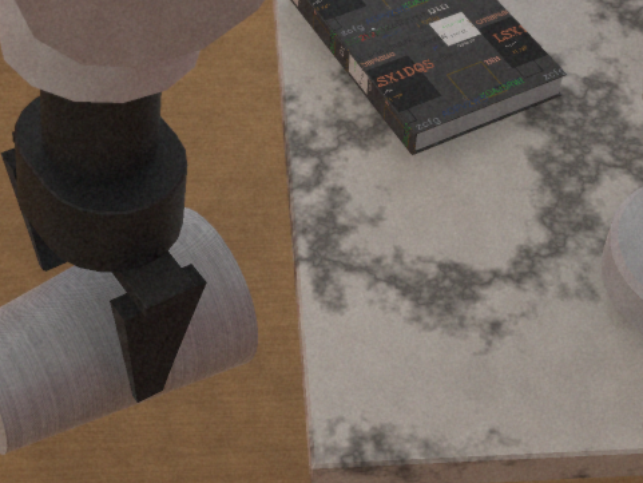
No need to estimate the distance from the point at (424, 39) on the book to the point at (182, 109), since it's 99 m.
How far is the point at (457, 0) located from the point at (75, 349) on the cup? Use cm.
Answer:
Roughly 49.7 centimeters.
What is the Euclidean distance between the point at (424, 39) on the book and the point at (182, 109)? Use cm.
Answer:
99 m can't be right. It looks like about 99 centimeters.
